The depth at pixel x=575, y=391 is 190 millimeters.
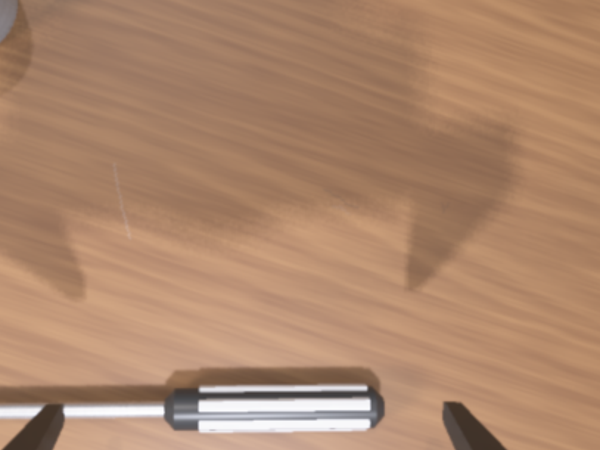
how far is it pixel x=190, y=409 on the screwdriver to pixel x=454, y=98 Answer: 102 millimeters.
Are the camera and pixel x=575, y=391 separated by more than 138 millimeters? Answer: Yes.
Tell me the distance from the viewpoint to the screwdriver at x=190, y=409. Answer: 169 millimeters.
